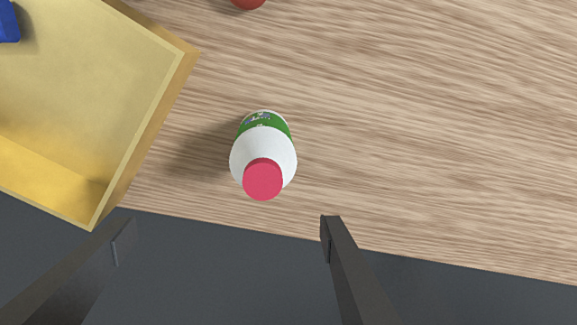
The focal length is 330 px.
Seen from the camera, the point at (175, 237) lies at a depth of 1243 millimetres.
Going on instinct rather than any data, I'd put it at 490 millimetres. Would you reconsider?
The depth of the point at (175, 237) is 1243 millimetres.
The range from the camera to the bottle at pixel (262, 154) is 257 millimetres.
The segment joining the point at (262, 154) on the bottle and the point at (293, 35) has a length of 157 millimetres.
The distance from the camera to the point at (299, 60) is 355 millimetres.
